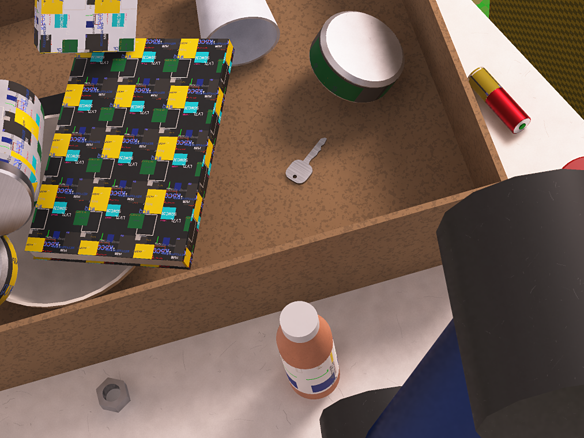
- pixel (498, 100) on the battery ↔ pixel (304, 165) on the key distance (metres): 0.19
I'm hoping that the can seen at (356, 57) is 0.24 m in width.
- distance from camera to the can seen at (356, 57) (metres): 1.145
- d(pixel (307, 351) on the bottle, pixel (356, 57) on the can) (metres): 0.301
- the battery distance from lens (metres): 1.159
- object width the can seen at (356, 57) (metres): 0.083
